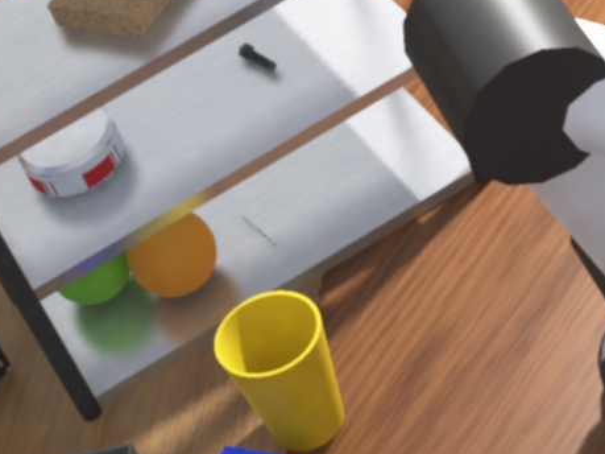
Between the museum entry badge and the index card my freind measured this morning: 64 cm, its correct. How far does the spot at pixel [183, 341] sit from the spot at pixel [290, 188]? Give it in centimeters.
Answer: approx. 18 cm
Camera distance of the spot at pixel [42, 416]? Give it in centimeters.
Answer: approx. 169 cm
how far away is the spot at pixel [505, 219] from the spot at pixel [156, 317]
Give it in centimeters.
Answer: approx. 31 cm
